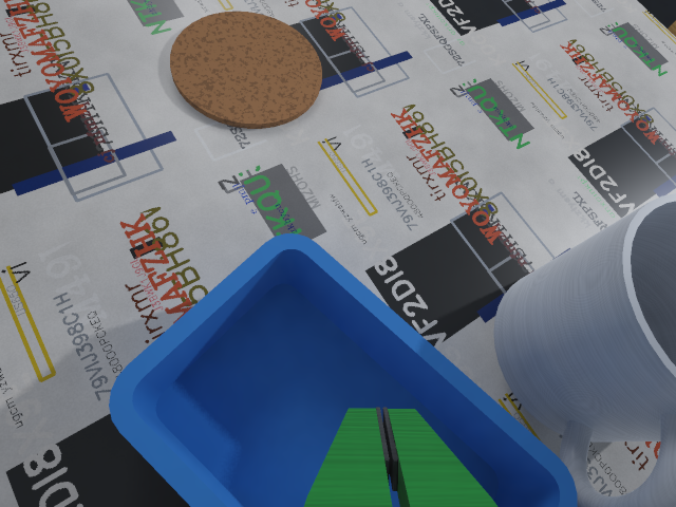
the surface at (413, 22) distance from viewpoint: 11.7 inches
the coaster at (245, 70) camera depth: 9.7 inches
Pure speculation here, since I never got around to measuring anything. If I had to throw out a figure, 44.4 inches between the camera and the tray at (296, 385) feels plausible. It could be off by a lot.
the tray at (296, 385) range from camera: 7.2 inches
